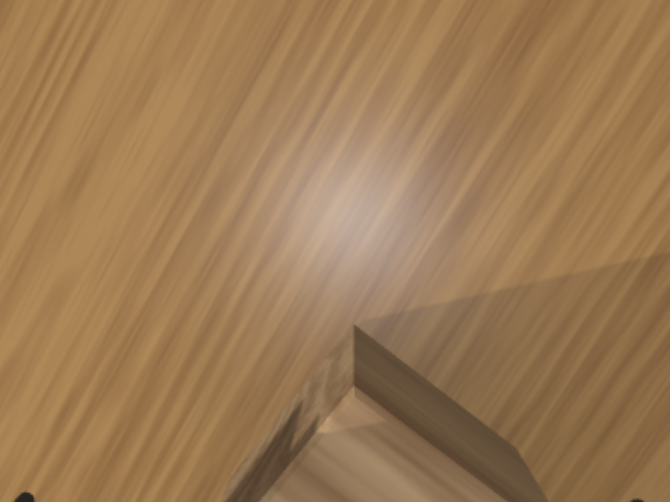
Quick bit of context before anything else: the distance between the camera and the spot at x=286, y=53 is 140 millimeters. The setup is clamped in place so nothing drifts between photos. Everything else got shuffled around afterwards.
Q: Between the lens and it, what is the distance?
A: 140 millimeters.
